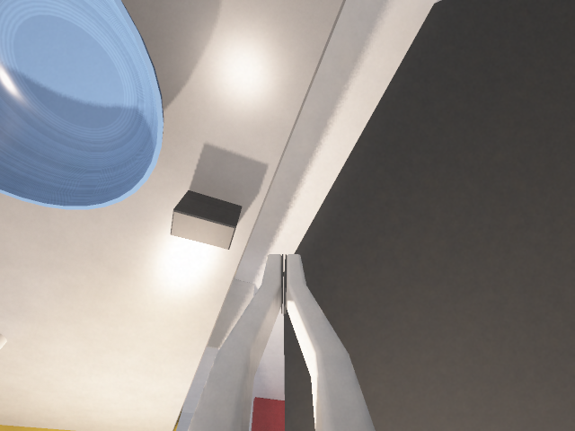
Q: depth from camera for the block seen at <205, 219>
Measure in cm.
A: 18.8
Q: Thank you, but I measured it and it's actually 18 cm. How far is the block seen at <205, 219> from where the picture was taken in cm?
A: 18
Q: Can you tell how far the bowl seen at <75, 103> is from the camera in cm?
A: 16.1
